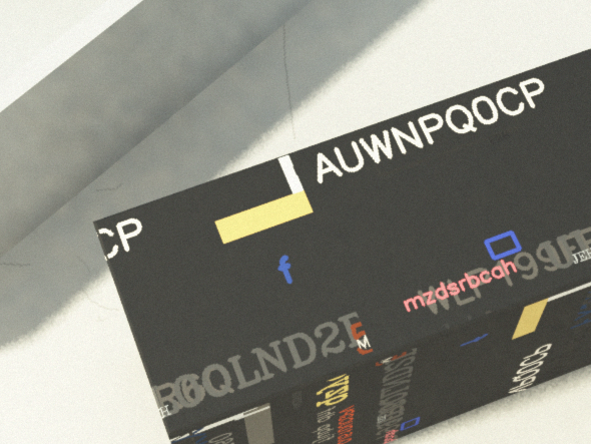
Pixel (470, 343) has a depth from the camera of 35.4 centimeters.
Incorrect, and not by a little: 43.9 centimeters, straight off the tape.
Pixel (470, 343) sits 43.9 centimeters from the camera.
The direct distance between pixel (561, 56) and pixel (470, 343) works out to 20.3 centimeters.
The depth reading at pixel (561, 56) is 59.3 centimeters.
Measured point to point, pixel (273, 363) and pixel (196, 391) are 2.6 centimeters apart.
